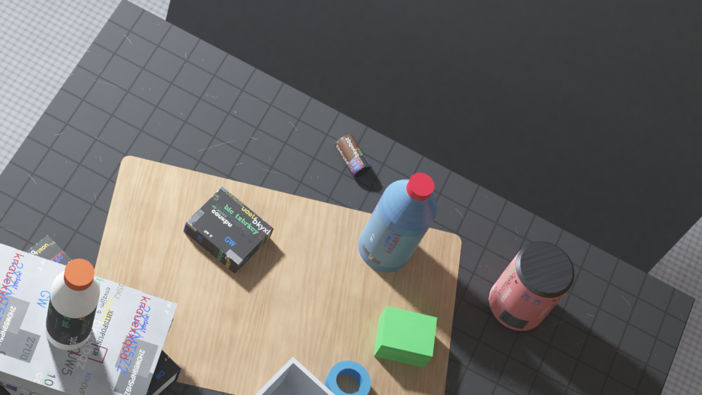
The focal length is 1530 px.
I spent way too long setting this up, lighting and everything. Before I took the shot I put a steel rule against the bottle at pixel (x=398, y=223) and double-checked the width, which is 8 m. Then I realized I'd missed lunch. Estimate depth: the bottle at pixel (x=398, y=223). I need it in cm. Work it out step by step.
8 m can't be right, so I'll go by the picture.
Actual span ≈ 6.6 cm
Opposite edges: (375, 207), (423, 236)
Span in pixels = sqrt((423 - 375)^2 + (236 - 207)^2) = 56 px
Distance from the camera = focal length * actual span / span in pixels = 1530 * 6.6 / 56 = 180.3 cm
